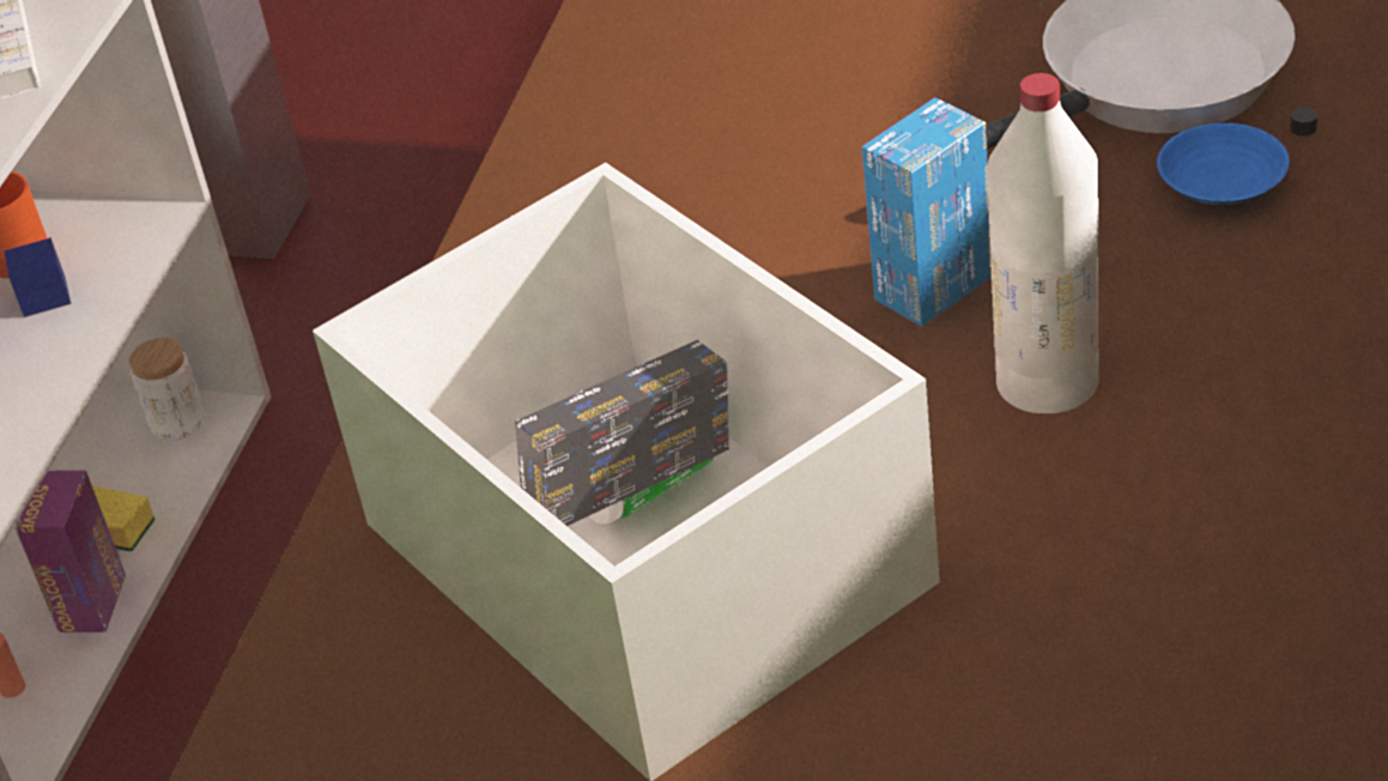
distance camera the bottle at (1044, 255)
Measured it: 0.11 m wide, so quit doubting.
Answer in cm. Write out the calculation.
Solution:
Physical size = 11.0 cm (given)
Edges: (990, 244), (1097, 242)
Size in pixels = √((1097 - 990)² + (244 - 242)²) = 107 px
Focal length ≈ 2580 px
Distance from the camera = focal length · physical size / size in pixels = 2580 · 11.0 / 107 = 265.2 cm
